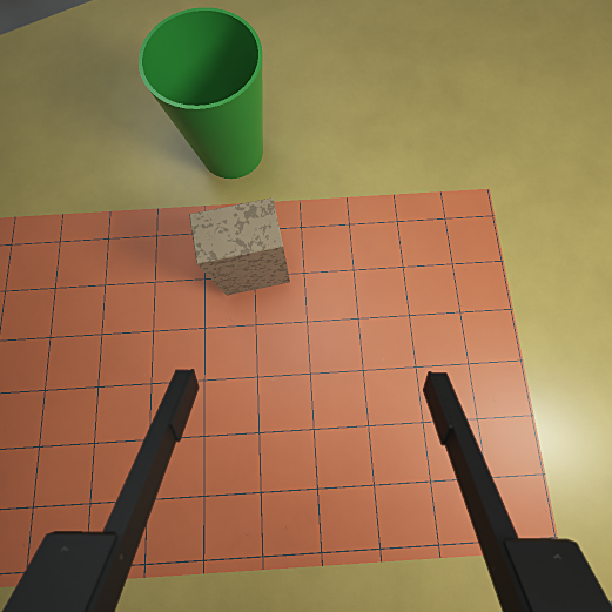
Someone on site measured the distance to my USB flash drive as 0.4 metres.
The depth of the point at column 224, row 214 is 0.24 metres.
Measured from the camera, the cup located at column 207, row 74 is 0.3 metres away.
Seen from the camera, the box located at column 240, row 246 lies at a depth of 0.23 metres.
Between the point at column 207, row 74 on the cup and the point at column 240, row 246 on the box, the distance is 0.18 metres.
